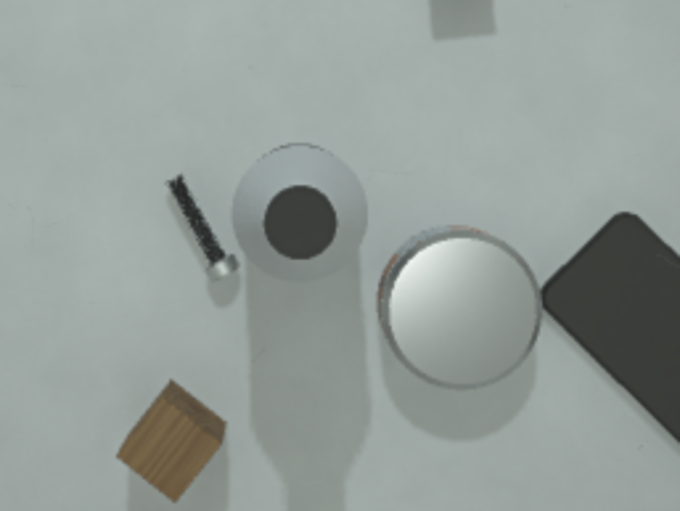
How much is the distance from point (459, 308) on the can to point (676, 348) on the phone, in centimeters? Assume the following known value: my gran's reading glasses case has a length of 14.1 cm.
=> 12.9 cm
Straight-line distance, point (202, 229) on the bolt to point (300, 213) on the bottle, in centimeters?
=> 14.7 cm
